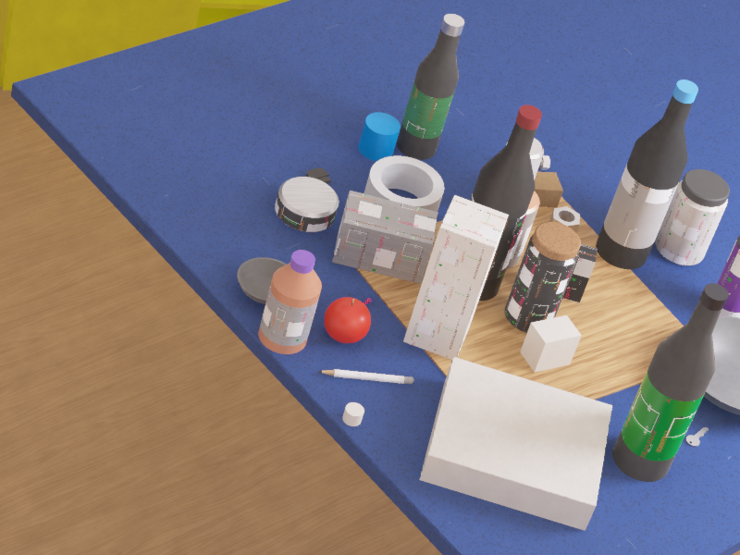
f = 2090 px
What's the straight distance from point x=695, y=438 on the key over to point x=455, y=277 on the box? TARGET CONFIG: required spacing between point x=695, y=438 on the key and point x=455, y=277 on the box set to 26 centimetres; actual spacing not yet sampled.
~39 centimetres
